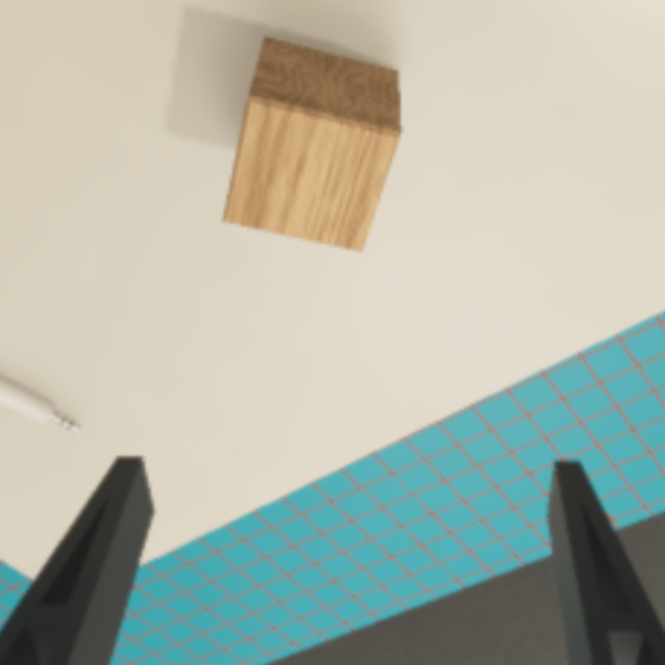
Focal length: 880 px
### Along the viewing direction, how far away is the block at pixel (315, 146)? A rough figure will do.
24 centimetres

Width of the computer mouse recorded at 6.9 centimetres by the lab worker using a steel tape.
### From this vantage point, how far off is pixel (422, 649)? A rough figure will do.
76 centimetres

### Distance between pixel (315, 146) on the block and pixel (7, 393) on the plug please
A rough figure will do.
18 centimetres

